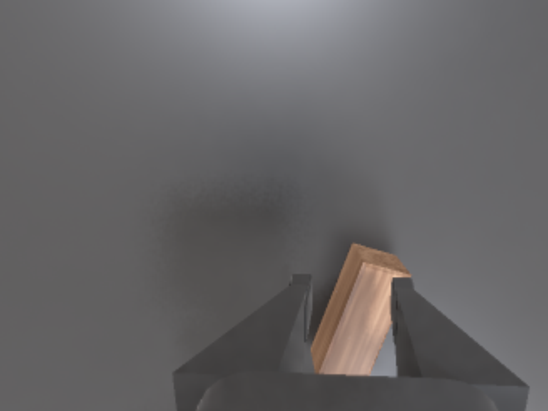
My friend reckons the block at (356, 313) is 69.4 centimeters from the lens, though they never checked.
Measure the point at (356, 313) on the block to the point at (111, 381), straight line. 10.9 centimeters
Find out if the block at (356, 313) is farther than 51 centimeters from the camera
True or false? false
